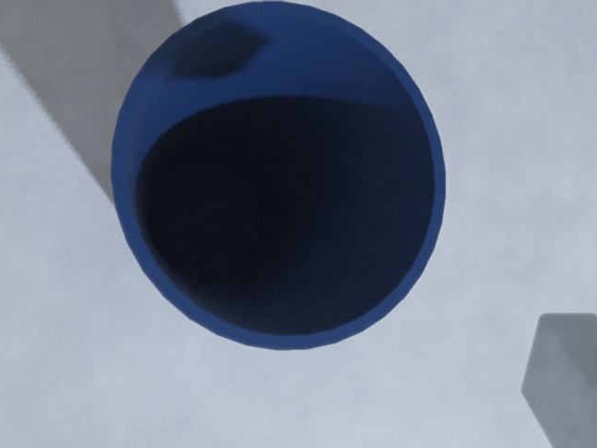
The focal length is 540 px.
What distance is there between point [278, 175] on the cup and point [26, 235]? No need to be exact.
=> approximately 10 cm
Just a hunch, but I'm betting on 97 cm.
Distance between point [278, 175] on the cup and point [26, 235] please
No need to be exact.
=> approximately 10 cm
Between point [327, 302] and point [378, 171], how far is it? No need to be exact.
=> approximately 4 cm
